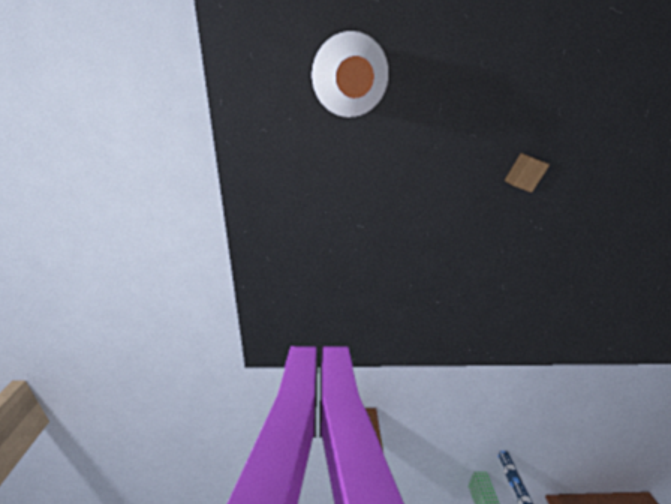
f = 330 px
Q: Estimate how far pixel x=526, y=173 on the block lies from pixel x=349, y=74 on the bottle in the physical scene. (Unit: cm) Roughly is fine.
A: Around 30 centimetres
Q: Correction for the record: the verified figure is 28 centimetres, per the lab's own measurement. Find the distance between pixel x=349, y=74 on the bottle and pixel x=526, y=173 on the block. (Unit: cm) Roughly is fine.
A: 28 centimetres
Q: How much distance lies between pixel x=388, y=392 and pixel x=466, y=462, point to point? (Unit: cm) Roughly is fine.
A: Around 81 centimetres
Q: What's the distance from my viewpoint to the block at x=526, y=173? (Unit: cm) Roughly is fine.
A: Around 40 centimetres
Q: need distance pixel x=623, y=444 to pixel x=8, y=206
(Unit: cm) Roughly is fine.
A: Around 313 centimetres
